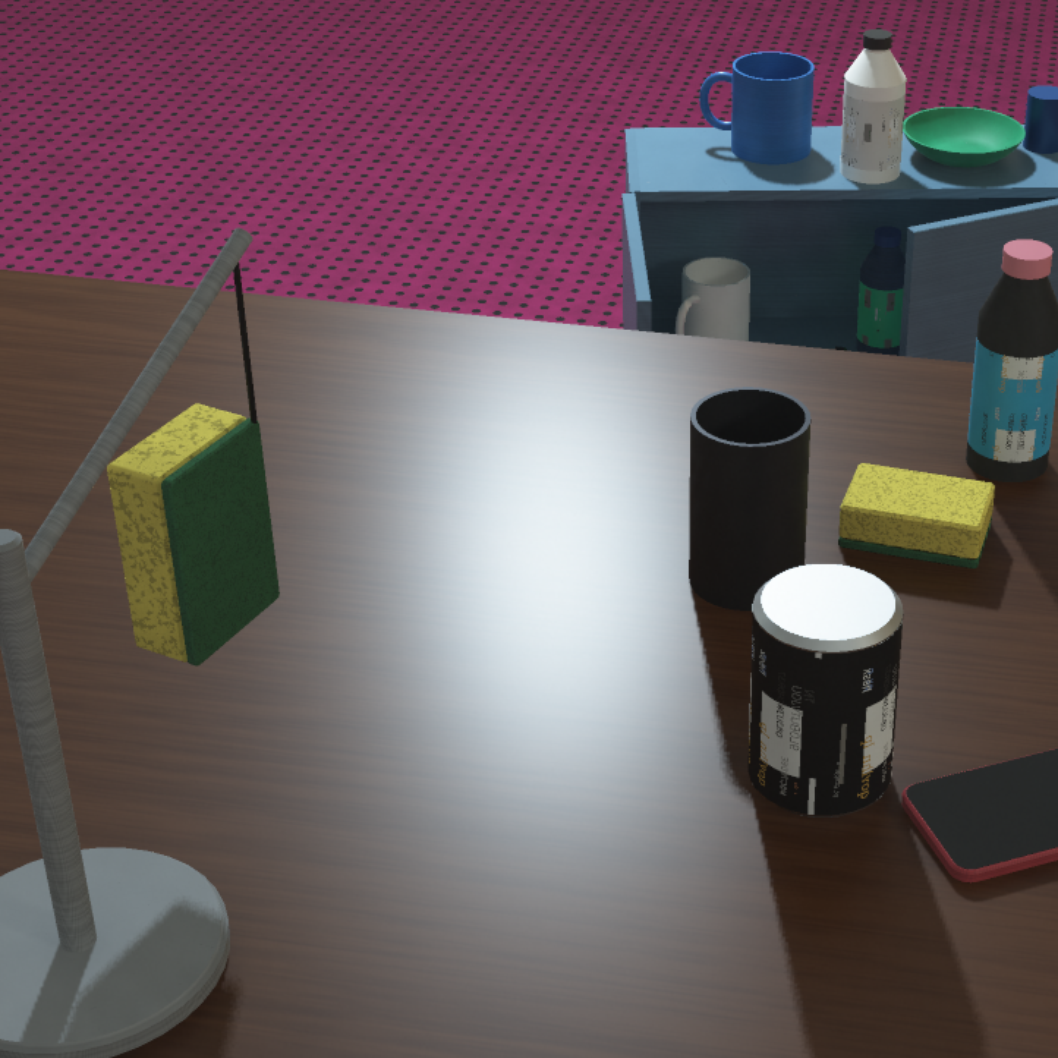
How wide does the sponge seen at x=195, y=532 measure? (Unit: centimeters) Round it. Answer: 7
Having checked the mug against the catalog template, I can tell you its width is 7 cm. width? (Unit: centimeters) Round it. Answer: 7
